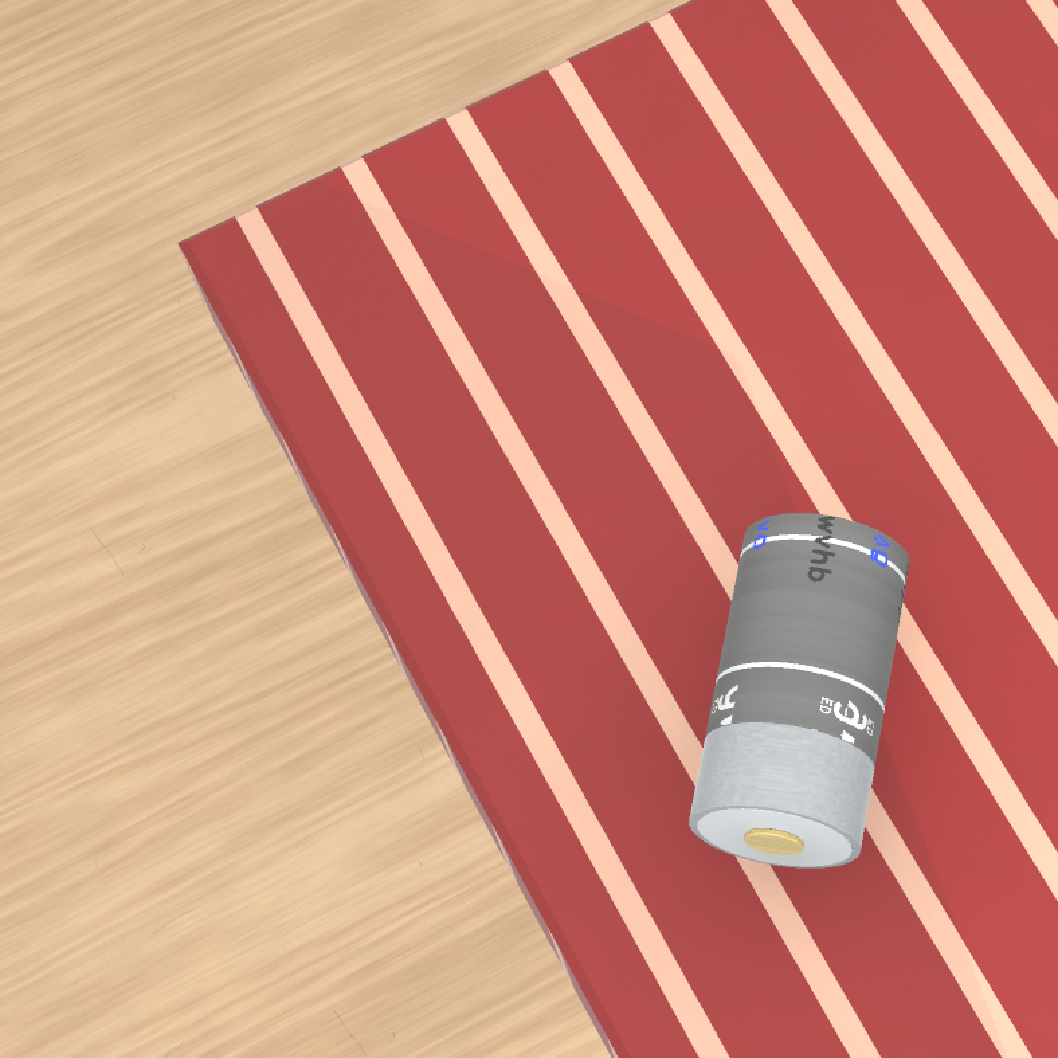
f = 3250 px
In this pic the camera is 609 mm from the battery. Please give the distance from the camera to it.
609 mm.
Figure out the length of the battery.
It's 67 mm long.
